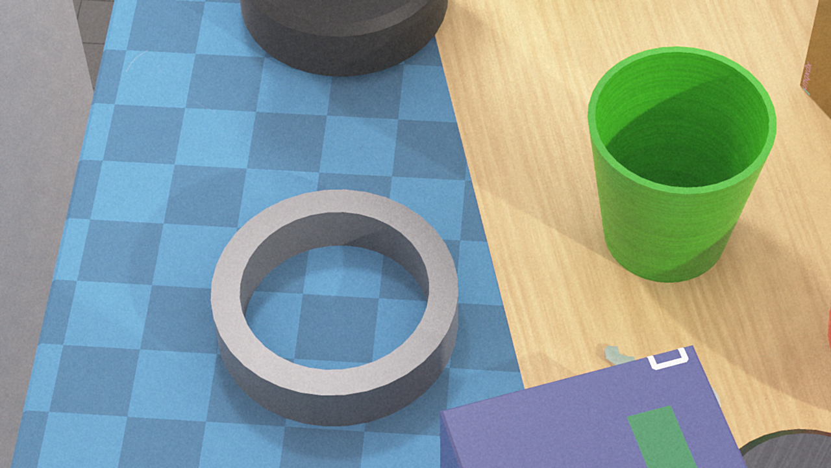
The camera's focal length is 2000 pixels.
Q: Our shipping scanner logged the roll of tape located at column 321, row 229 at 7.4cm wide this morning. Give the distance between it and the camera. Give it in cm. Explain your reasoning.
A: Actual span = 7.4 cm (from the question)
Endpoints: (212, 308), (458, 308)
Apparent span = 458 - 212 = 246 px
Depth = focal length * actual span / apparent span = 2000 * 7.4 / 246 = 60.2 cm
